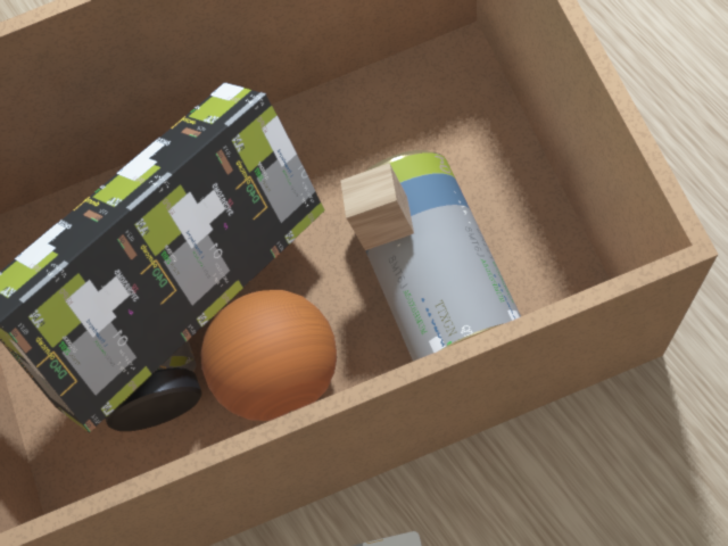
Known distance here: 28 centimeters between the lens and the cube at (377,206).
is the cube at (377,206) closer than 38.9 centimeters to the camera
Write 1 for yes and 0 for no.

1

